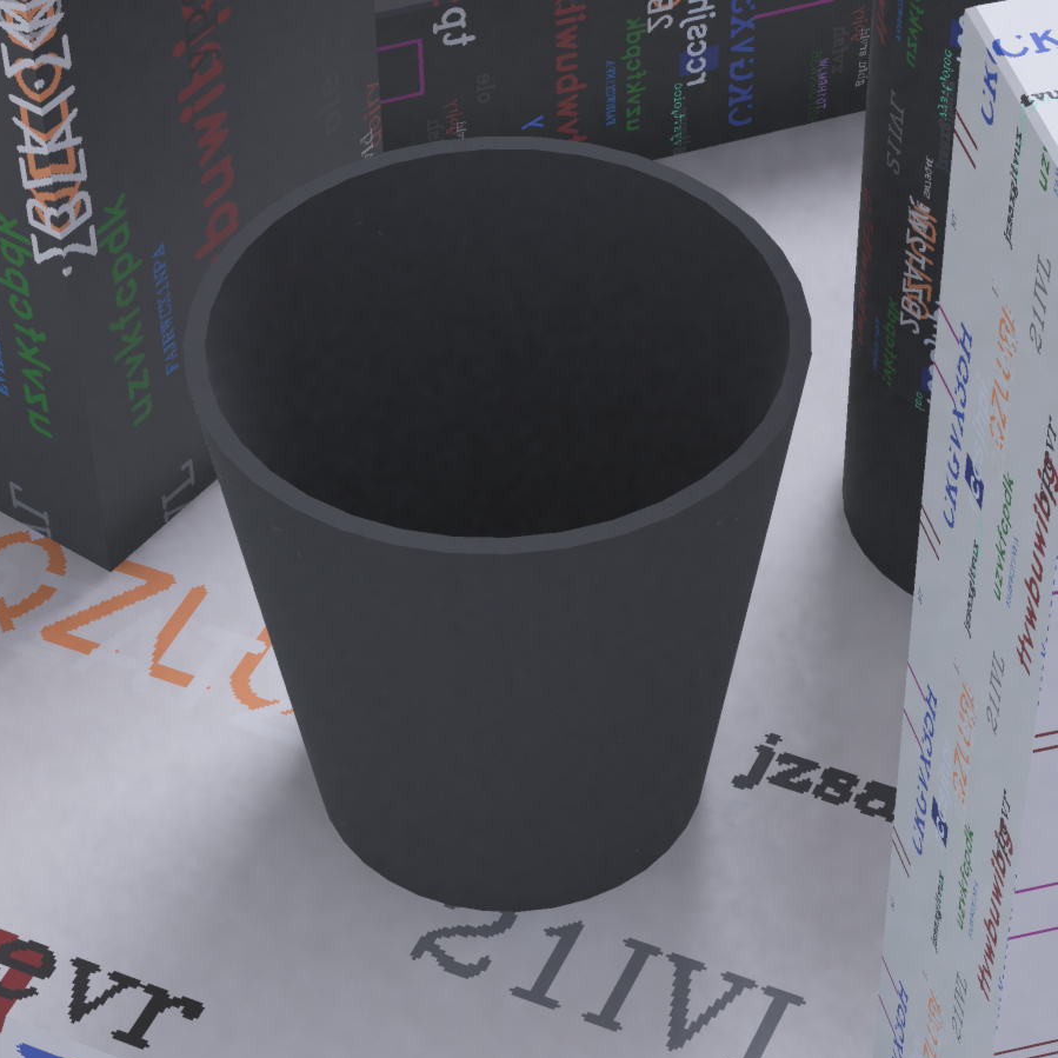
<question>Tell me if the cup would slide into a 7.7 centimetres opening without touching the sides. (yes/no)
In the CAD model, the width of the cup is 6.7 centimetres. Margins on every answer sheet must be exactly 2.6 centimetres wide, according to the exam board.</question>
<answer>yes</answer>
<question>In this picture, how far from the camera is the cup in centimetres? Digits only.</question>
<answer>44.5</answer>
